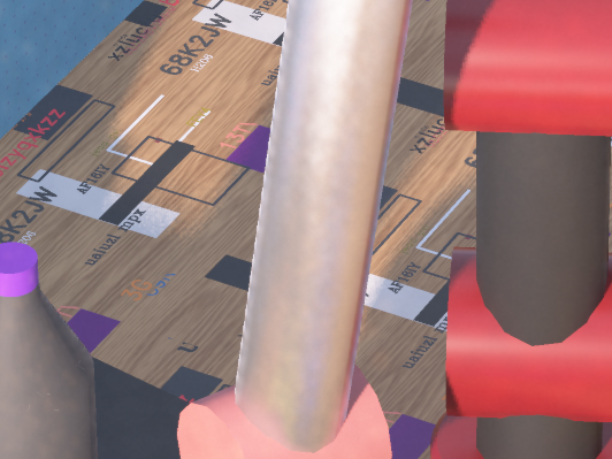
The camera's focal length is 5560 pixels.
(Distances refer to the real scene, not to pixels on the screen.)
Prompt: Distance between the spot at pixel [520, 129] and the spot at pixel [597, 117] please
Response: Around 0.05 metres

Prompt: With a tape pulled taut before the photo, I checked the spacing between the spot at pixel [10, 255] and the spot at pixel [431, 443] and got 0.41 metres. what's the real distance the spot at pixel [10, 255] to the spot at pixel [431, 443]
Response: 0.41 metres

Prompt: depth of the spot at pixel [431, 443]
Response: Around 3.4 metres

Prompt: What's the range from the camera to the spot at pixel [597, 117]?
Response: Around 3.14 metres

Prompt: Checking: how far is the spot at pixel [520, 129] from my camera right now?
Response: Around 3.16 metres

